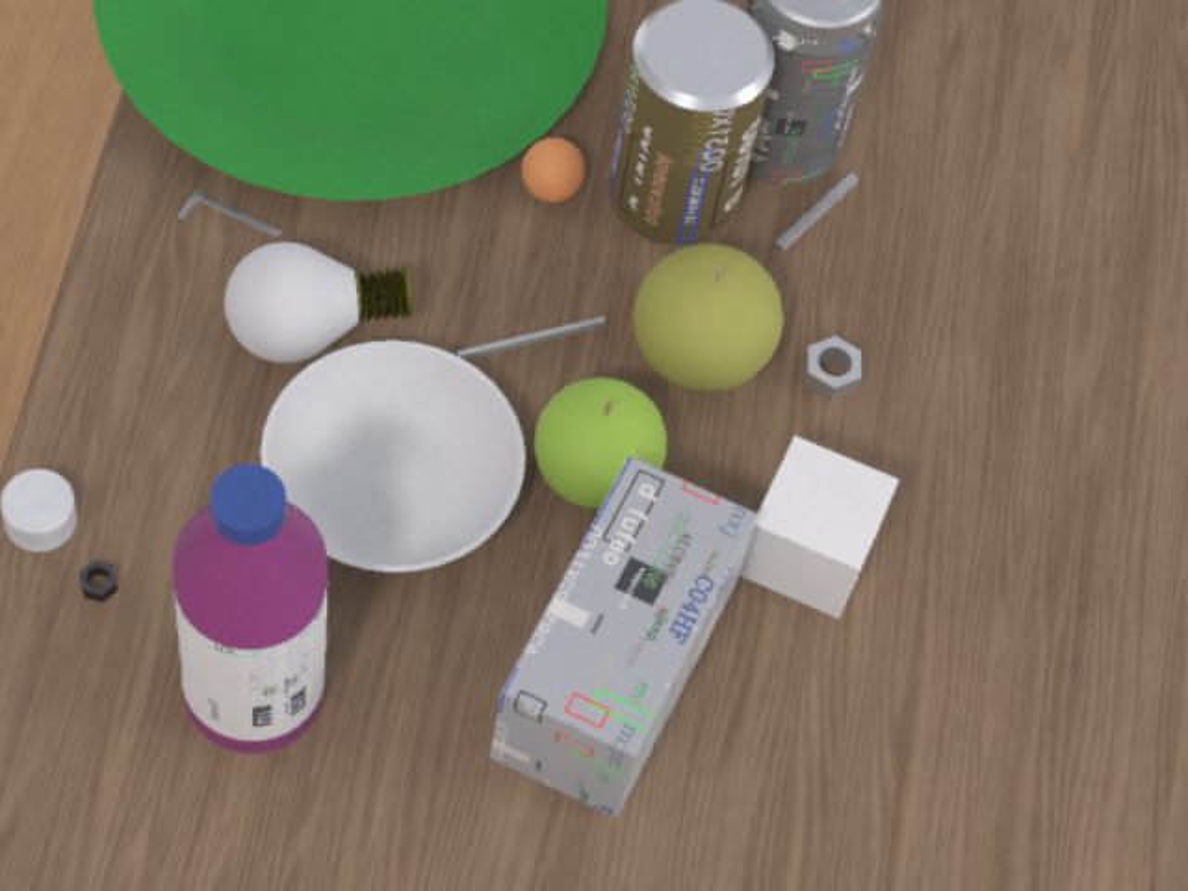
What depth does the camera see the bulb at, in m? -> 1.264
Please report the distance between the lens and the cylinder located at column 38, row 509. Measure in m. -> 1.241
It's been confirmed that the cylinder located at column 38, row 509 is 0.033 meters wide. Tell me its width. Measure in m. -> 0.033
